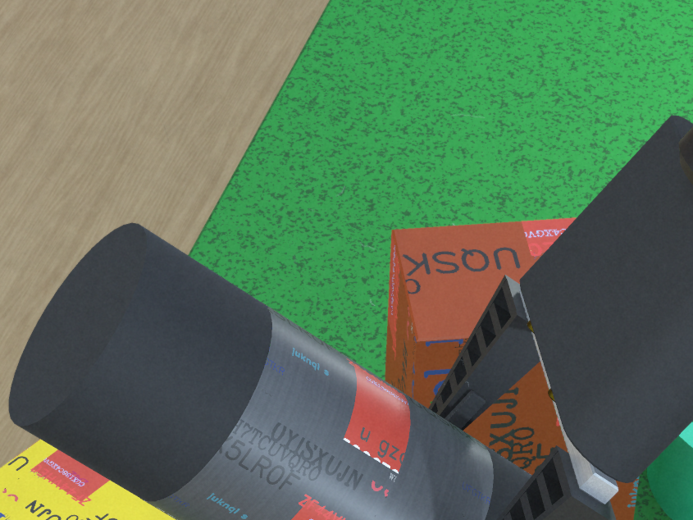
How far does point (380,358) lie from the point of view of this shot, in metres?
1.187 m.

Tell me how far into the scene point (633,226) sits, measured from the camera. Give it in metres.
0.666 m.

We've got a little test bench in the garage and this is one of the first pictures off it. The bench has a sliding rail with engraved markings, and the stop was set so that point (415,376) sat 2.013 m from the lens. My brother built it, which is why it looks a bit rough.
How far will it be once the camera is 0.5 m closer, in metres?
1.513 m.

